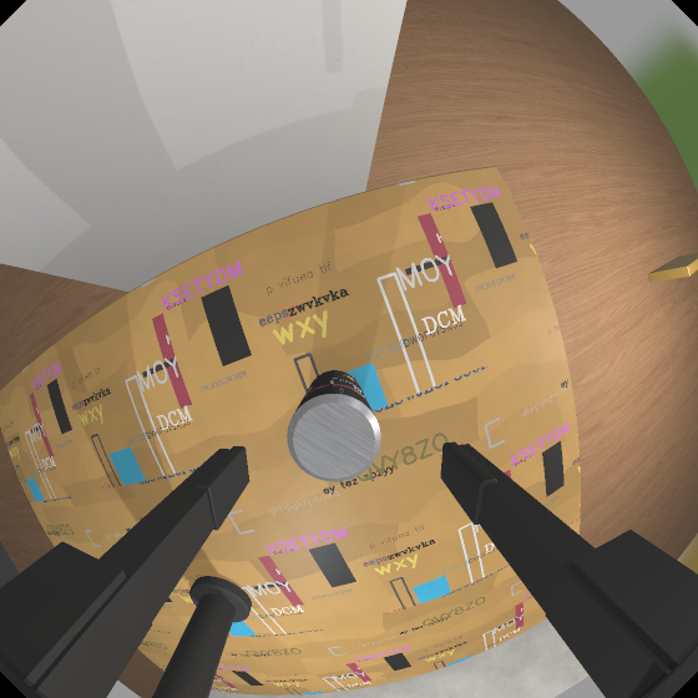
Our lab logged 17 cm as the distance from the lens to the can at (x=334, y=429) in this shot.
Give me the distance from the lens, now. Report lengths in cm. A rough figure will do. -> 17 cm
